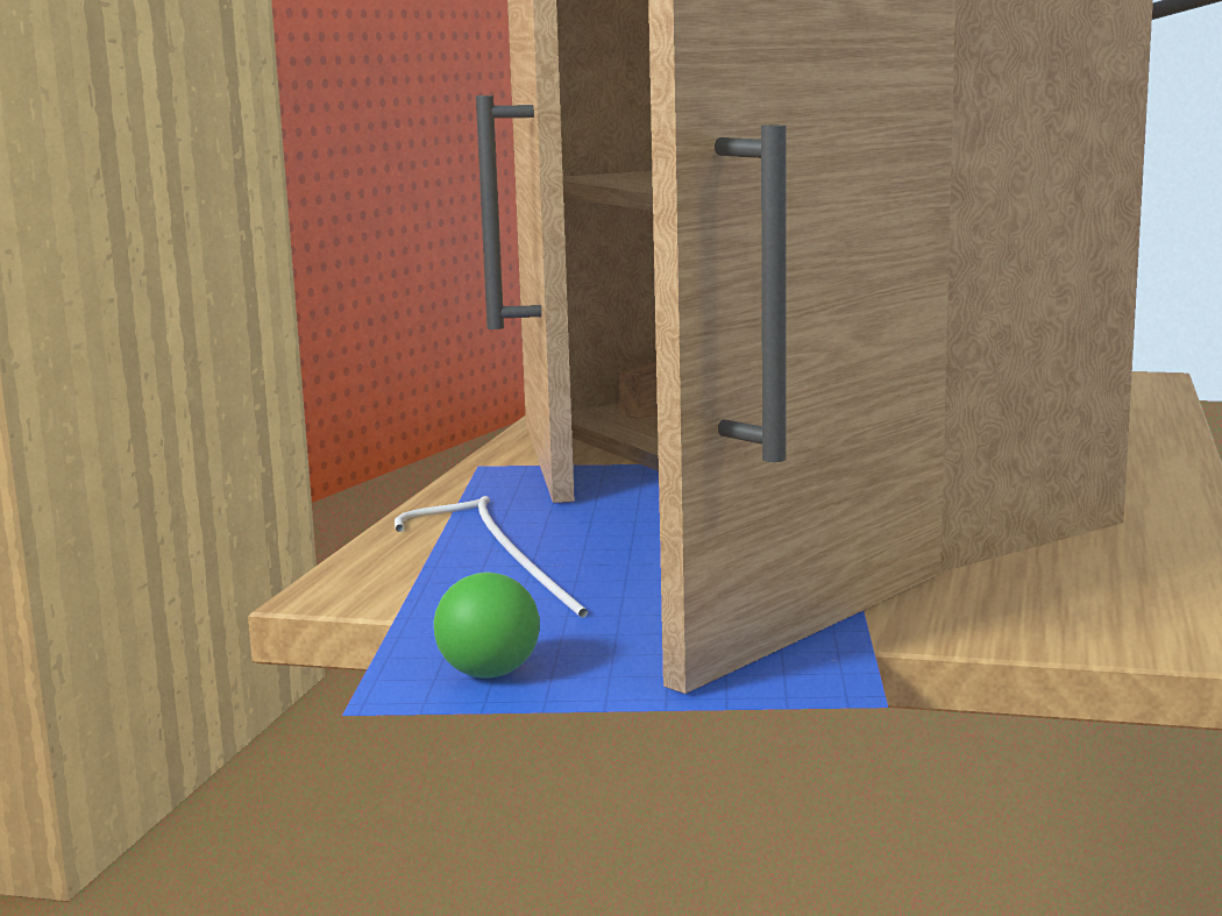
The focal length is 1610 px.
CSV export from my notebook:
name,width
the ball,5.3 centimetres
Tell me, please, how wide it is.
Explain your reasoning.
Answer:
Actual size ≈ 5.3 cm, as given
No estimate is needed, so the answer is 5.3 cm.
